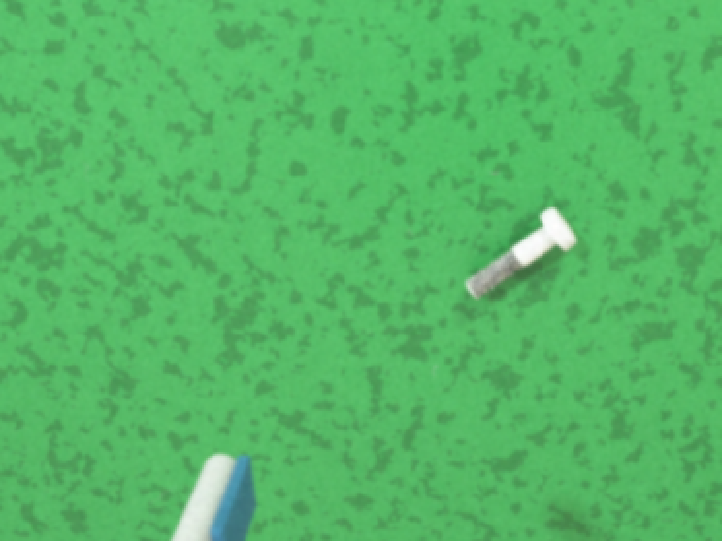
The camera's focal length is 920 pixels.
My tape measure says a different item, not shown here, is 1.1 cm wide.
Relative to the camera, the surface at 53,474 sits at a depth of 28.5 cm.
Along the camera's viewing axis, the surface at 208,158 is 24.4 cm out.
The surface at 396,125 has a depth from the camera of 23.6 cm.
